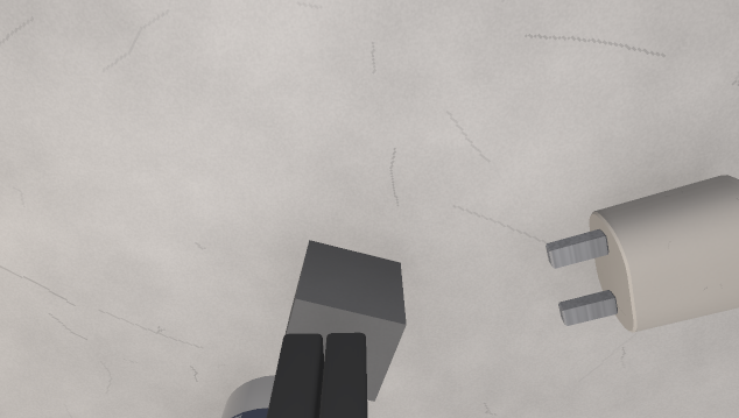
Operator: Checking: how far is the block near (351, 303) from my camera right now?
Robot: around 13 cm
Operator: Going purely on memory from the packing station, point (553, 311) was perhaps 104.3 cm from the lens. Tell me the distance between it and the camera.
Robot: around 16.4 cm
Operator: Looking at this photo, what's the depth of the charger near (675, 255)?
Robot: around 12.4 cm
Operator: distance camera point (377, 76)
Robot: around 12.9 cm
